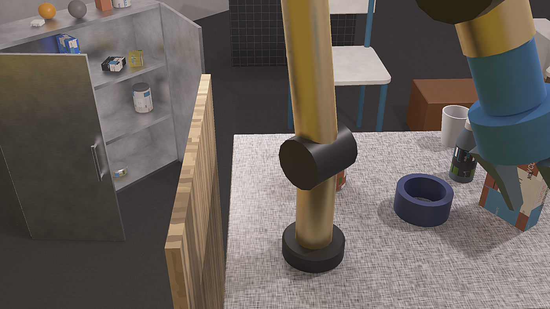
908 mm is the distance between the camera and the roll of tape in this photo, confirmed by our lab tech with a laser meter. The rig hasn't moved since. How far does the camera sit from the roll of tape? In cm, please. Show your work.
Distance = 90.8 cm (as stated)
No estimate is needed, so the answer is 90.8 cm.
